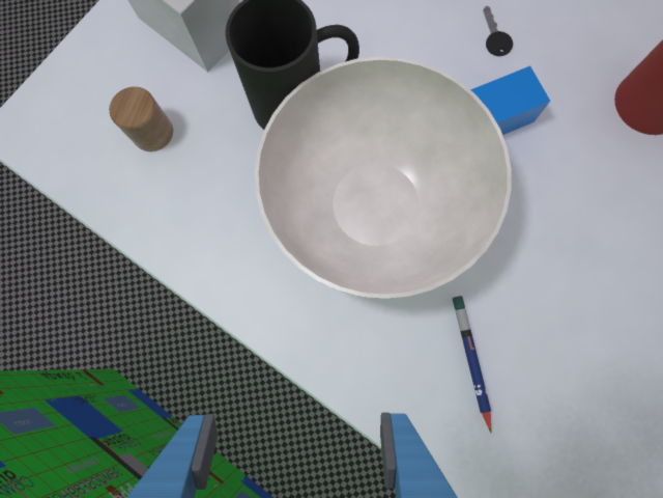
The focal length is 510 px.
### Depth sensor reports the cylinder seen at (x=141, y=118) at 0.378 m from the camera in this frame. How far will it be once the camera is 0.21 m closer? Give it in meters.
That would be 0.168 m.

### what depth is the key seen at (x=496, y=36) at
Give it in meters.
Depth: 0.431 m.

